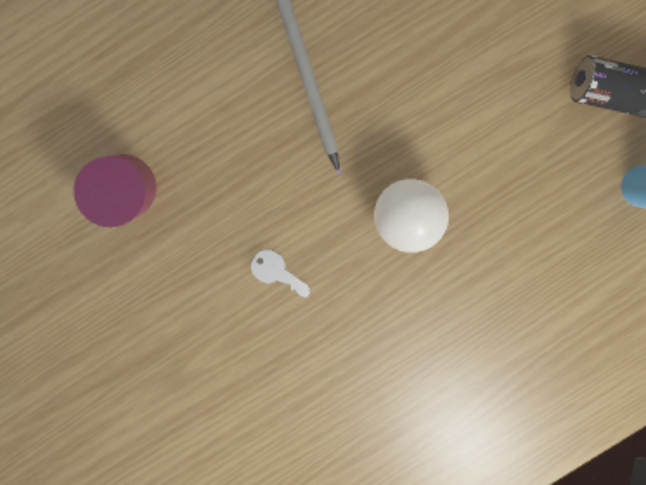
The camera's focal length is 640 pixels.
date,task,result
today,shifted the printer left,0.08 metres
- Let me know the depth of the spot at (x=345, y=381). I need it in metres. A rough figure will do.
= 0.39
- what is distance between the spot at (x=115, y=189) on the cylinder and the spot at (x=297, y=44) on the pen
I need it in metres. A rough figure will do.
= 0.13
